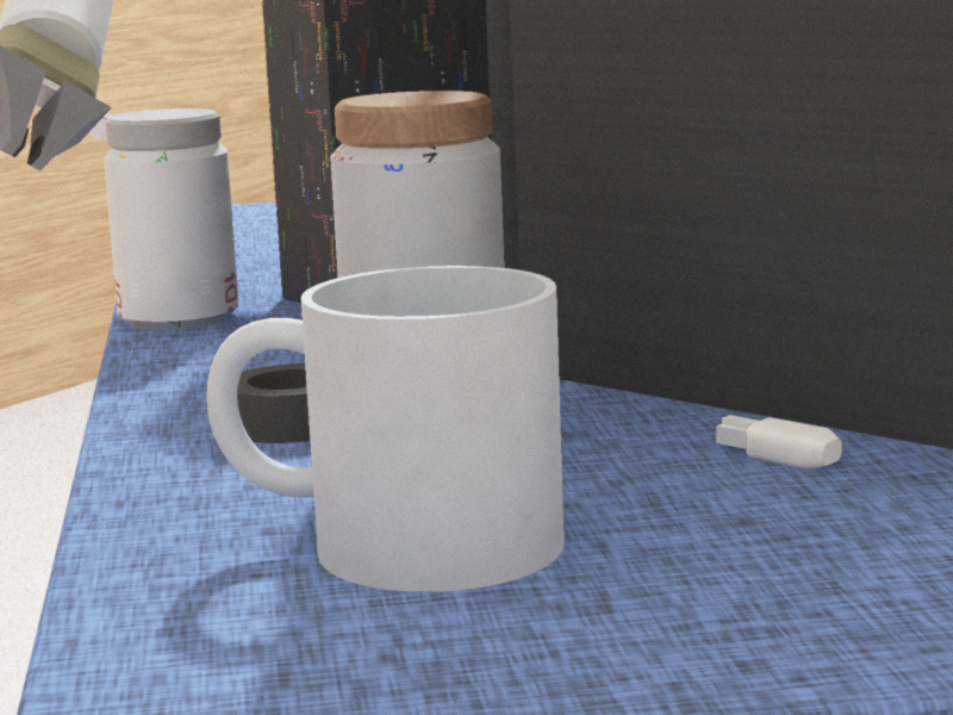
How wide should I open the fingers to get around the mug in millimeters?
approx. 113 mm

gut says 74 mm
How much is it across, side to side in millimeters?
approx. 113 mm

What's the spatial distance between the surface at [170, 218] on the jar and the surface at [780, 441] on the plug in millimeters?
approx. 367 mm

